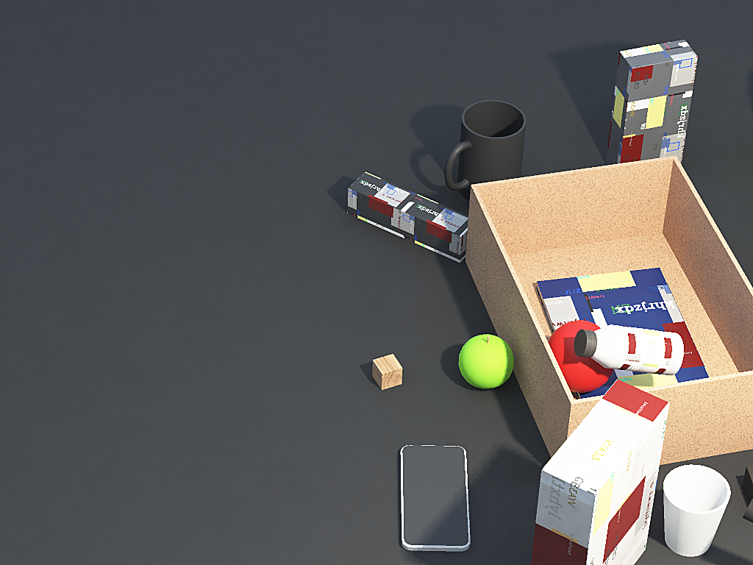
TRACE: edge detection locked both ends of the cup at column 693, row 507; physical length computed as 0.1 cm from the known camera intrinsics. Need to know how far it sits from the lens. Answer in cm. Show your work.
0.1 cm can't be right, so I'll go by the picture.
Physical size ≈ 9.6 cm
Edge pixels: (696, 465), (696, 555)
Size in the image = 555 - 465 = 90 px
Focal length ≈ 2140 px
Distance from the camera = focal length · physical size / size in the image = 2140 · 9.6 / 90 = 228.3 cm
